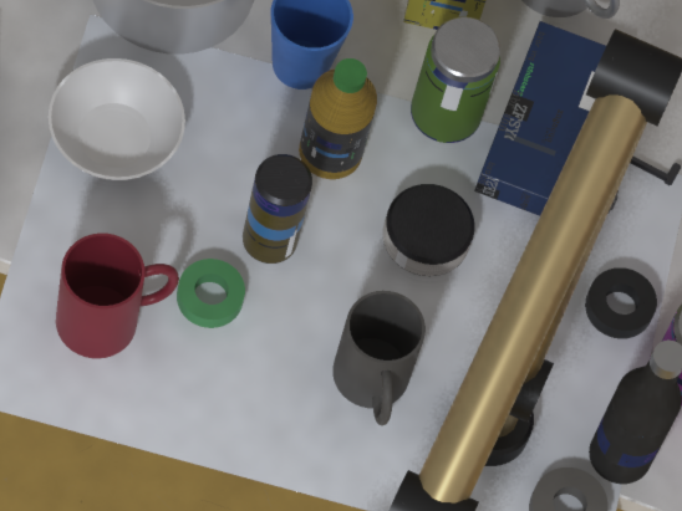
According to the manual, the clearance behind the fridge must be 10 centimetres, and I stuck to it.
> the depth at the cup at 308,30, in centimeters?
345 centimetres
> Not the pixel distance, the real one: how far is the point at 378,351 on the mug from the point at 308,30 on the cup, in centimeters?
34 centimetres
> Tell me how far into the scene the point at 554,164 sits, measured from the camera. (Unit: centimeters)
340 centimetres
